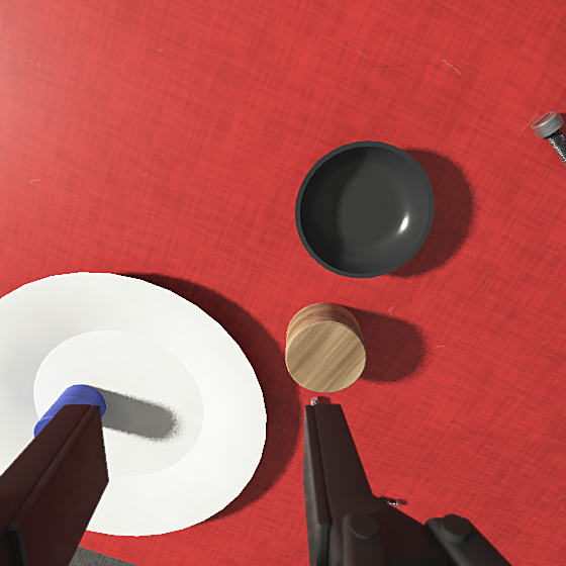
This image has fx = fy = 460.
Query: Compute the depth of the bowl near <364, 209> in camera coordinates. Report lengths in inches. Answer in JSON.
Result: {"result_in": 11.3}
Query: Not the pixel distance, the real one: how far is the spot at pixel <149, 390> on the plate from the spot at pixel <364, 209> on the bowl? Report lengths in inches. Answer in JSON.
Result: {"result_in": 7.9}
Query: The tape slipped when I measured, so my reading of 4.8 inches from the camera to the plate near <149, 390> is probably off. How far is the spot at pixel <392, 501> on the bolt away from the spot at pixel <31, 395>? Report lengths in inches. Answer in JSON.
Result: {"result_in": 11.3}
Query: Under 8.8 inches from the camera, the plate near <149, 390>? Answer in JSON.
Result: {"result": false}
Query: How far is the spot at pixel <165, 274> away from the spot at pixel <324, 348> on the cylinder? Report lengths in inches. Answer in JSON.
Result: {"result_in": 4.6}
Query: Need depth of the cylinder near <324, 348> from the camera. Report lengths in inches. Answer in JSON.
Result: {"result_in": 11.4}
